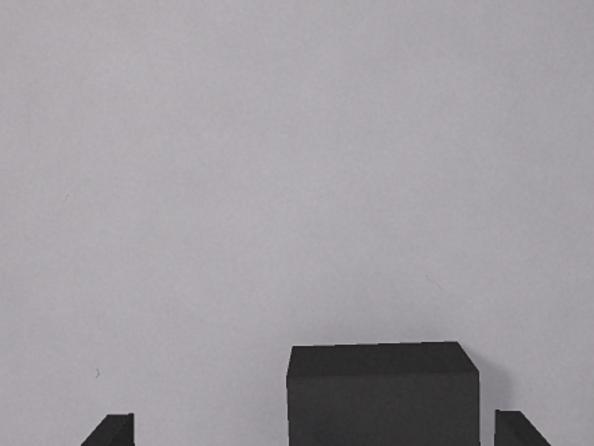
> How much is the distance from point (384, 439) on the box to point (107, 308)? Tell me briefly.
Around 127 mm, point to point.
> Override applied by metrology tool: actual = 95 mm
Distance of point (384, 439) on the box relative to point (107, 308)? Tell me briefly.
It comes to 95 mm.
